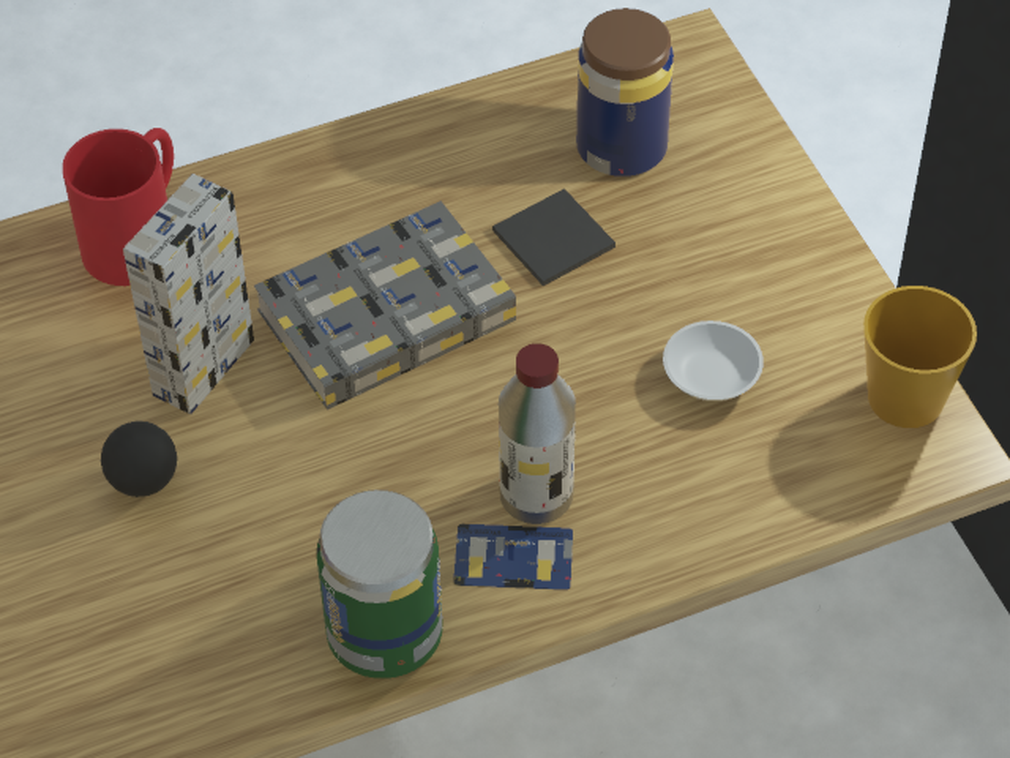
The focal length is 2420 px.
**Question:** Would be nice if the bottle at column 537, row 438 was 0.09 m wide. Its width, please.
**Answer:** approx. 0.05 m

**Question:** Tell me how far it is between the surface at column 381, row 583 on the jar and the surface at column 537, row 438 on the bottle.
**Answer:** approx. 0.17 m

